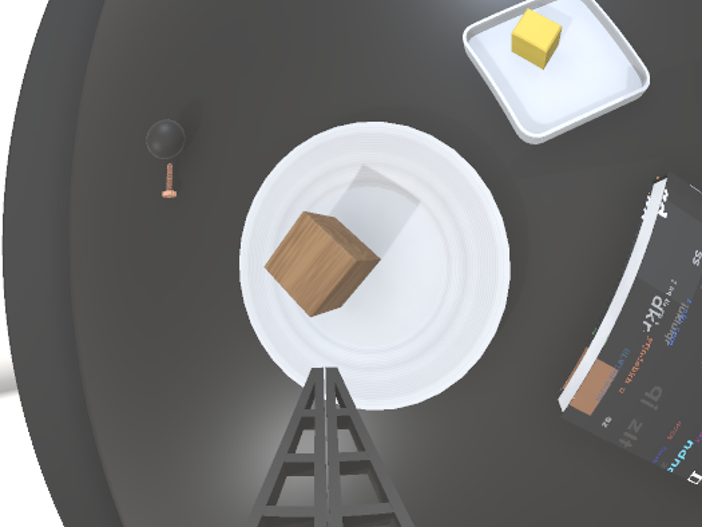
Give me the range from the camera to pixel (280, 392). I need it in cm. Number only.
27.1
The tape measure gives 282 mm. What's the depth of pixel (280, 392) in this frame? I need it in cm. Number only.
28.2
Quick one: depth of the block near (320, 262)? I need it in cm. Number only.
20.6
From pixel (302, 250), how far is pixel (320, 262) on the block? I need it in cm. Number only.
1.4
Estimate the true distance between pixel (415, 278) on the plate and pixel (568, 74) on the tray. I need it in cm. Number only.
18.1
